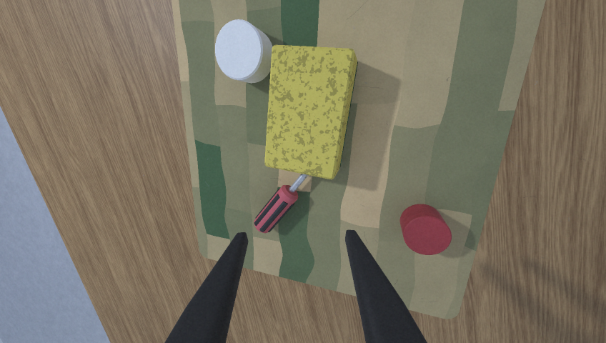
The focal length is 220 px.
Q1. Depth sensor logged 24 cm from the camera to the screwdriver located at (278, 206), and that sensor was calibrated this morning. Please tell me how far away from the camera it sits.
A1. 24 cm.

